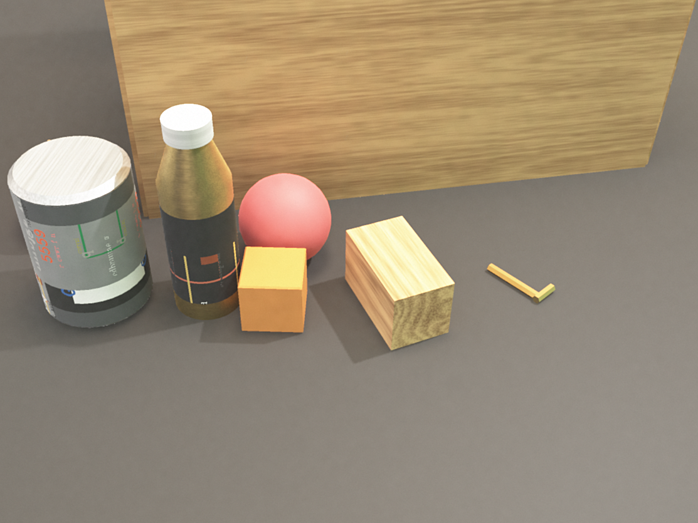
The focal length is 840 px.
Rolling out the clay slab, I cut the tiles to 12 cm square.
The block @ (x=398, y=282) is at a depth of 53.8 cm.
